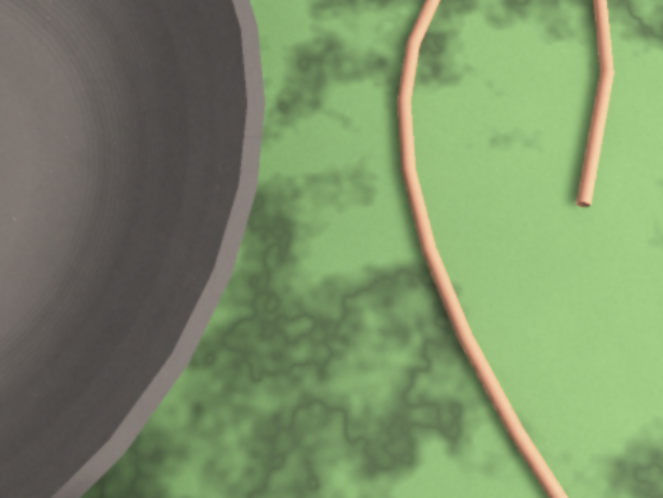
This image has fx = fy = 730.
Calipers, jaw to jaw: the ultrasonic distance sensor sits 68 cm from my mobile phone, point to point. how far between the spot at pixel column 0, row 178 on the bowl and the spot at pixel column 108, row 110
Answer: 2.7 cm.
